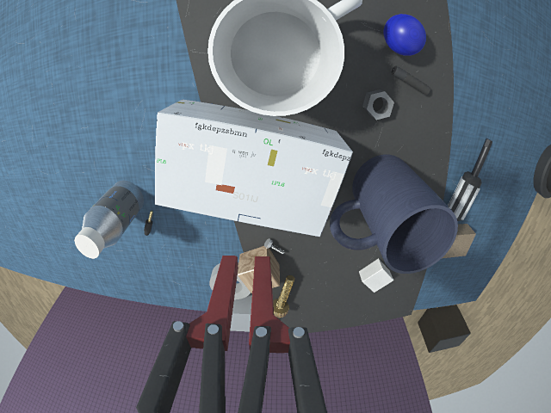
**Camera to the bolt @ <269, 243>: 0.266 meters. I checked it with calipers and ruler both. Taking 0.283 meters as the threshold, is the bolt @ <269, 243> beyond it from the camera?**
no

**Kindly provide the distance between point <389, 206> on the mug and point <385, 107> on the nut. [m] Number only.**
0.087

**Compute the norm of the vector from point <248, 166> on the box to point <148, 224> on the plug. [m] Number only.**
0.148

